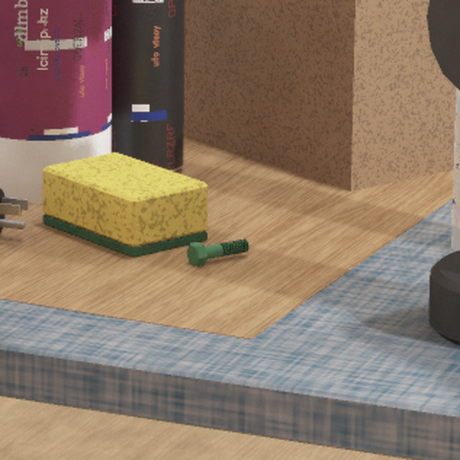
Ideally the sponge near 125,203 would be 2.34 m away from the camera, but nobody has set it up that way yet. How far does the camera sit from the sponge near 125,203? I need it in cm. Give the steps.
Real size ≈ 10.6 cm
Edge pixels: (43, 177), (207, 232)
Apparent size = √((207 - 43)² + (232 - 177)²) = 173 px
Focal length ≈ 3310 px
Distance from the camera = focal length · real size / apparent size = 3310 · 10.6 / 173 = 202.8 cm
